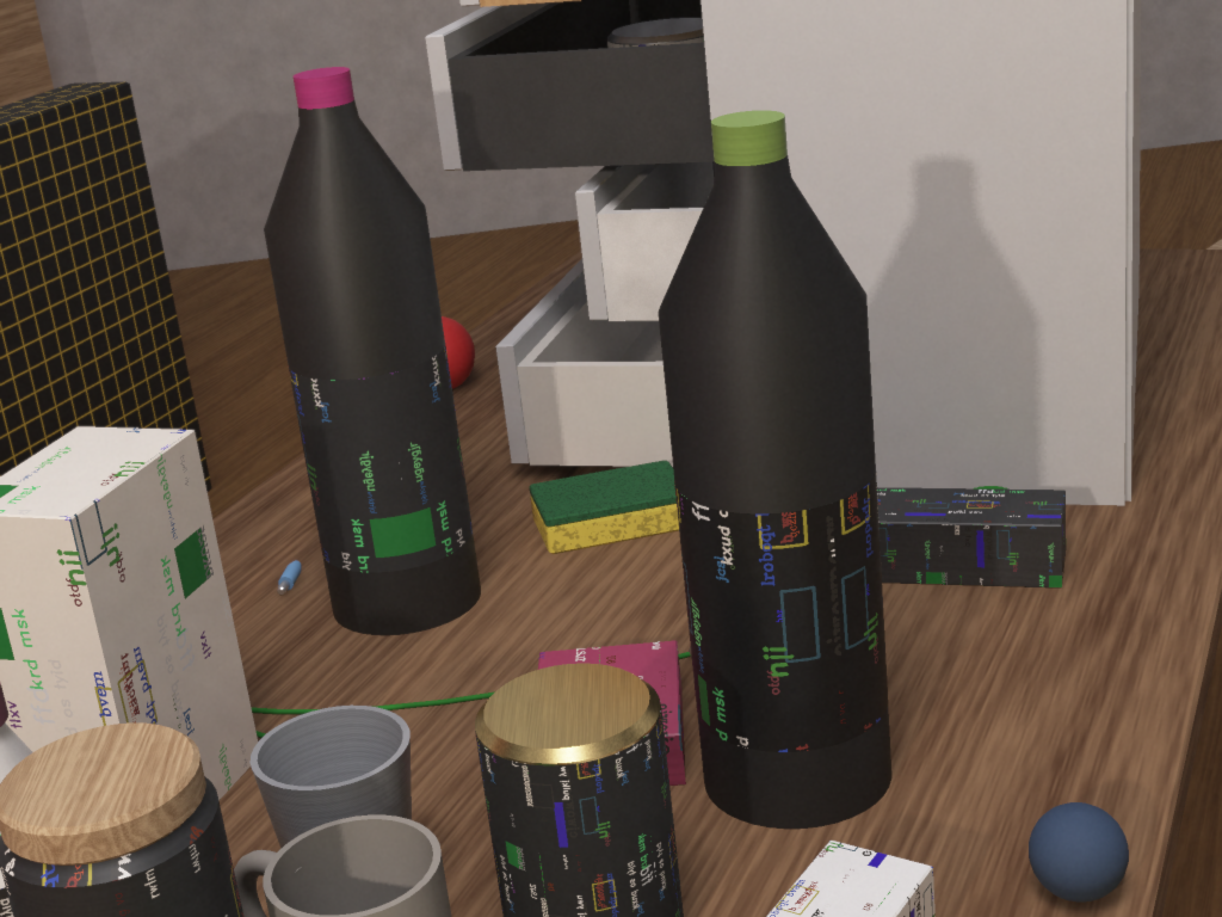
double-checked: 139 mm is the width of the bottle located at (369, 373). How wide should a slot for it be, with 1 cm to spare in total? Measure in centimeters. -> It works out to 14.9 cm.
